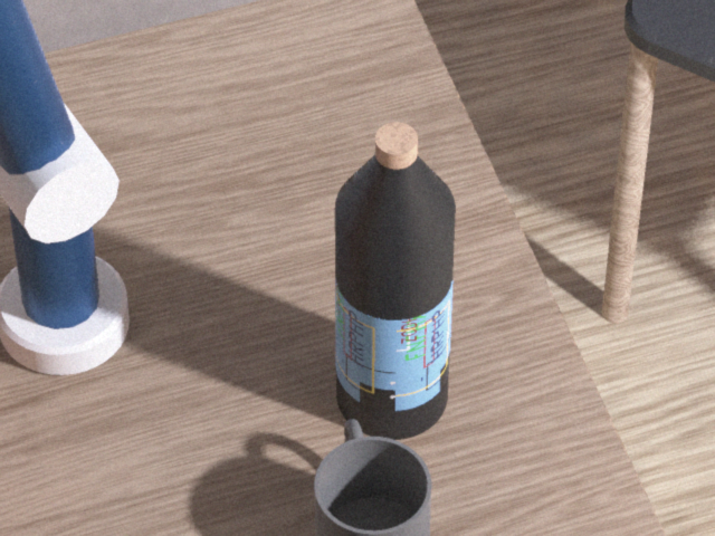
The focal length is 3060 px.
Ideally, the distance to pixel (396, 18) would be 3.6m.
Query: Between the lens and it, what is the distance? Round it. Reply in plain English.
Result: The depth at pixel (396, 18) is 2.7m.
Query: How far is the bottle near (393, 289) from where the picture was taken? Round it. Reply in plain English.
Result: The bottle near (393, 289) has a depth from the camera of 2.2m.
